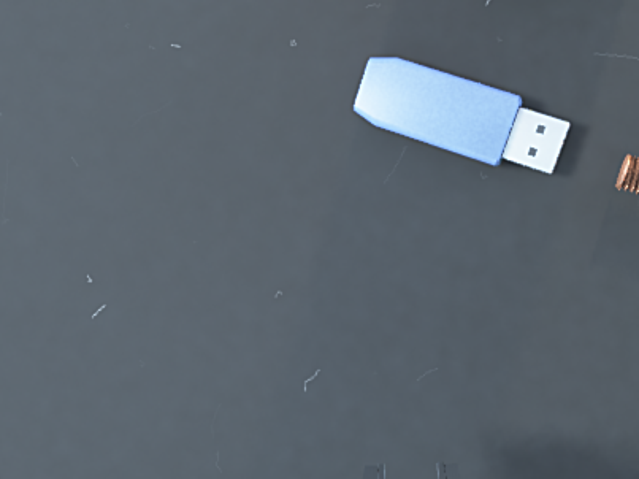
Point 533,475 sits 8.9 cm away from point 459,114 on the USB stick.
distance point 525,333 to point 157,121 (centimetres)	11.2
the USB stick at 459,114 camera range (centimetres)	13.9
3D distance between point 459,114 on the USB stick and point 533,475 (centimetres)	8.9
